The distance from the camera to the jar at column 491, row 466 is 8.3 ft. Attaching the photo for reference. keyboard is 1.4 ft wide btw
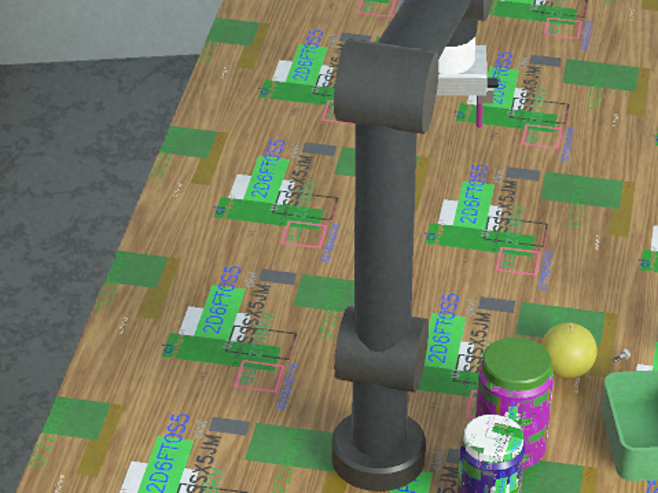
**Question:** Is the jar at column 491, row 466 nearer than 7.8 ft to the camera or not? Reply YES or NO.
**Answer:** NO

